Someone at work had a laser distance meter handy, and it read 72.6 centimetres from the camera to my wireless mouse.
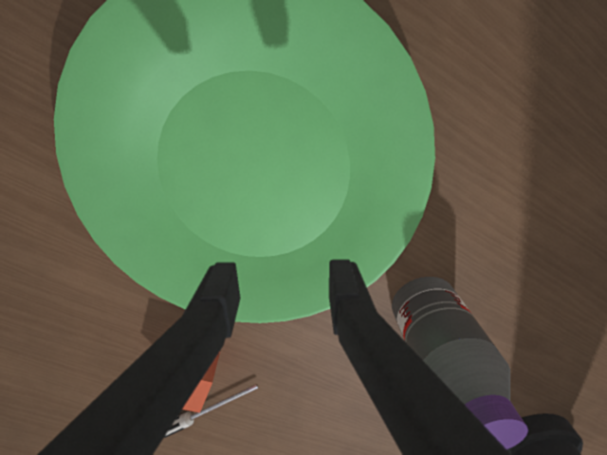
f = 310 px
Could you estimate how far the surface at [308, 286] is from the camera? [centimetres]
22.4 centimetres
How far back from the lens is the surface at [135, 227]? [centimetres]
19.9 centimetres
